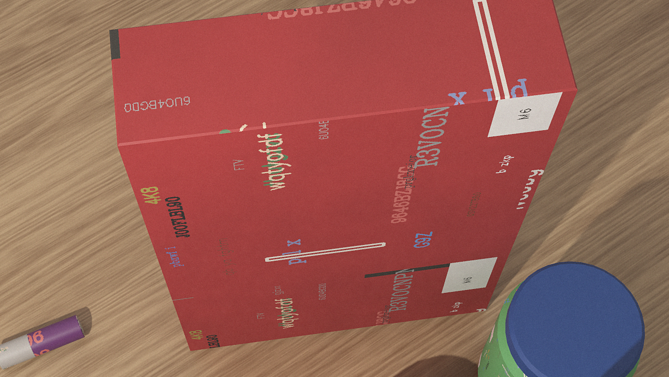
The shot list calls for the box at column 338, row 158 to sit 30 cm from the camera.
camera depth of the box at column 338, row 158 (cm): 45.4
